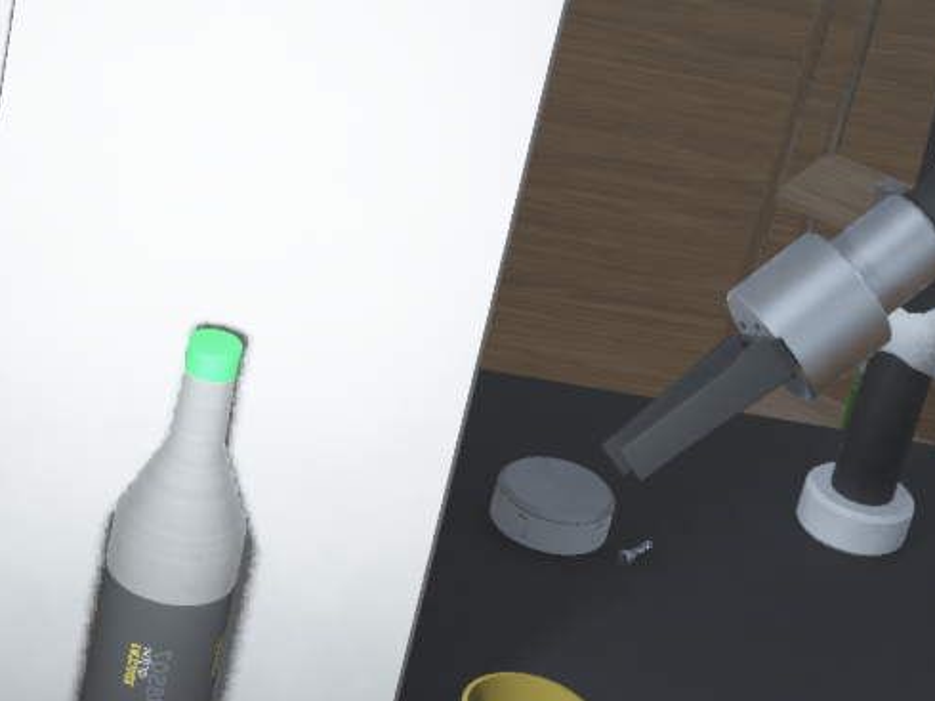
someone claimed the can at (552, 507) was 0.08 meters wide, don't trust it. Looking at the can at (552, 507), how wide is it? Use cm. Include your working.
Depth ~ 220.5 cm
Edge pixels: (494, 491), (610, 523)
Size in the image = sqrt((610 - 494)**2 + (523 - 491)**2) = 120 px
Focal length ~ 3140 px
Physical size = depth * size in the image / focal length = 220.5 * 120 / 3140 = 8.4 cm
